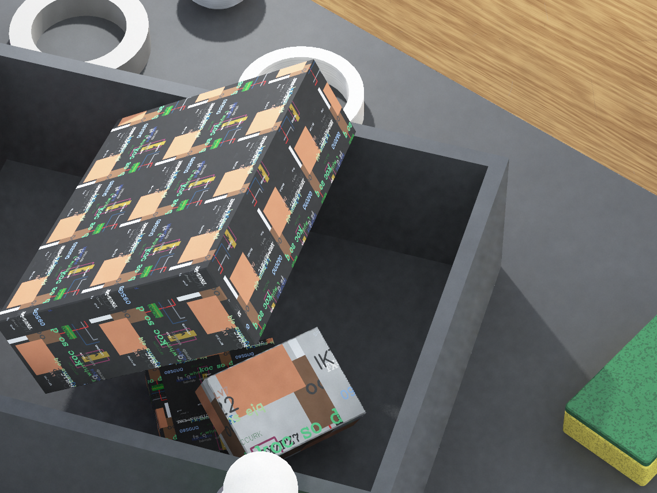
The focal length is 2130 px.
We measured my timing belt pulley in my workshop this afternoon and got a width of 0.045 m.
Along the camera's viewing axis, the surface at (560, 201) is 1.6 m out.
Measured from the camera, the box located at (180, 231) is 1.34 m away.
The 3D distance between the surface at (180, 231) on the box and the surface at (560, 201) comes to 0.38 m.
